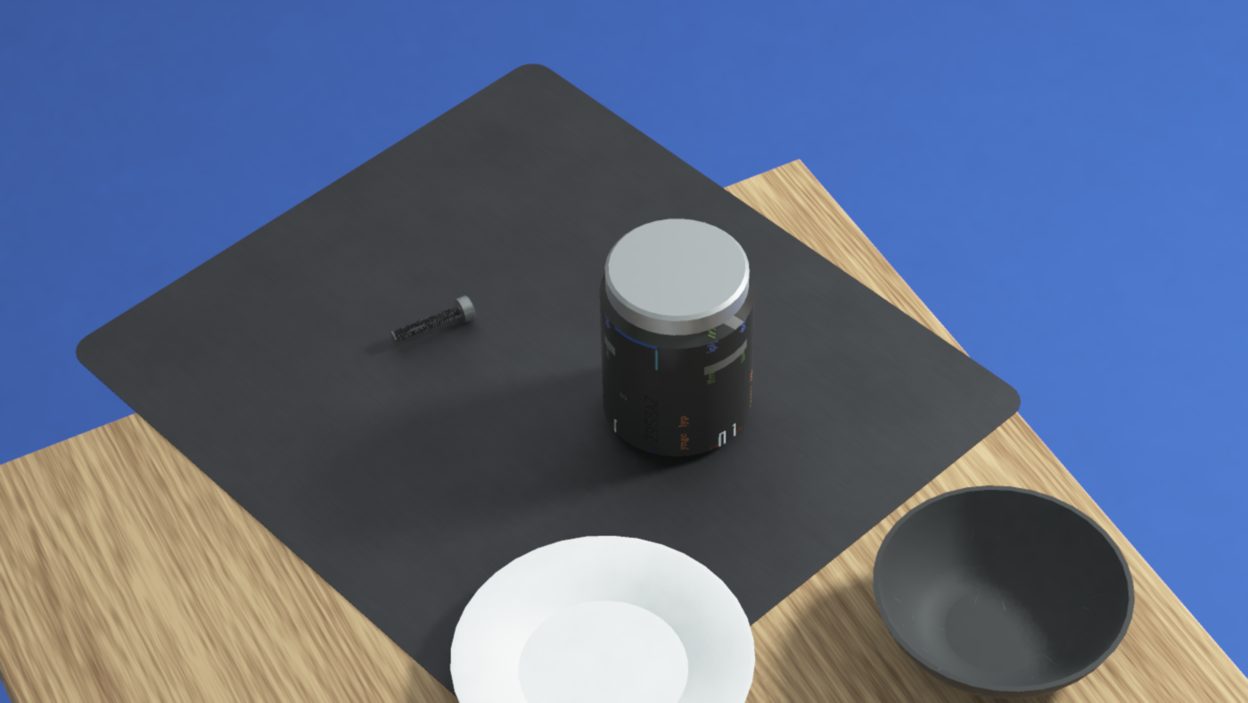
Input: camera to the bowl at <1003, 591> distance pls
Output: 1.41 m.
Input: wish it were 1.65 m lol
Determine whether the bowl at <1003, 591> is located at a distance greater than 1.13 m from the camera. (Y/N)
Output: Y.
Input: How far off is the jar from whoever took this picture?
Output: 1.41 m.
